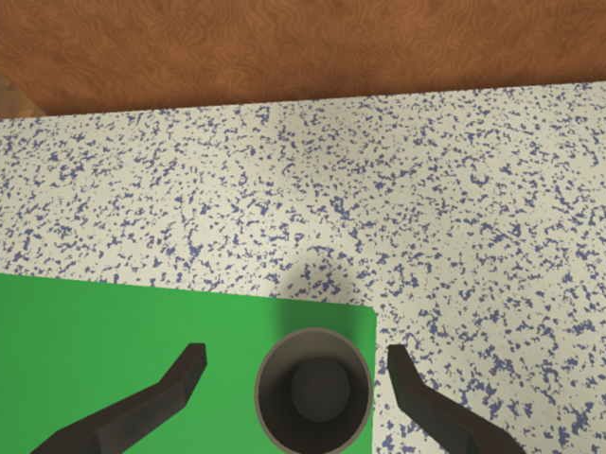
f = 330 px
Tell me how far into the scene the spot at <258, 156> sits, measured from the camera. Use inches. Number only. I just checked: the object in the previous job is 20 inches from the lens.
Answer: 16.8
